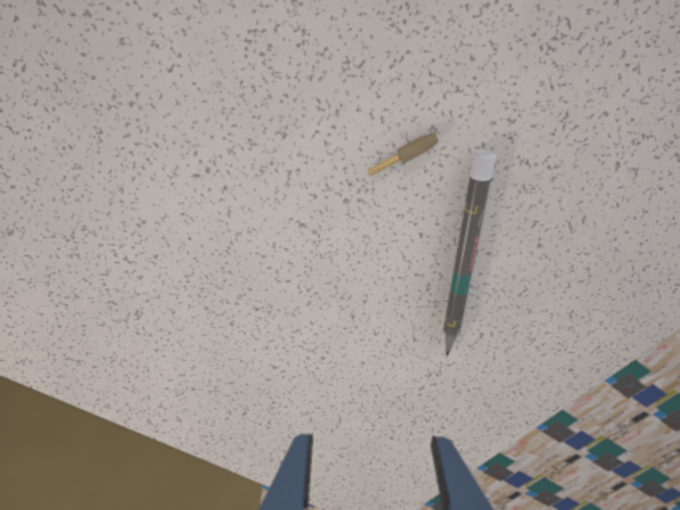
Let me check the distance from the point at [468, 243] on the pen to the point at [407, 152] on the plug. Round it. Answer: 0.06m.
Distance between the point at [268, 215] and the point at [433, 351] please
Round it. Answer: 0.14m.
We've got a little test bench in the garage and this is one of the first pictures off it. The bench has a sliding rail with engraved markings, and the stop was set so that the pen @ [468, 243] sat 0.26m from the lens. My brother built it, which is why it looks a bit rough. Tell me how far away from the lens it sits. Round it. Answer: 0.26m.
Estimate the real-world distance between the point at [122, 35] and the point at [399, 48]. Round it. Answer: 0.13m.
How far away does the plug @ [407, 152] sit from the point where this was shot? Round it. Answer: 0.23m.
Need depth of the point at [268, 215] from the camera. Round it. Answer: 0.26m.
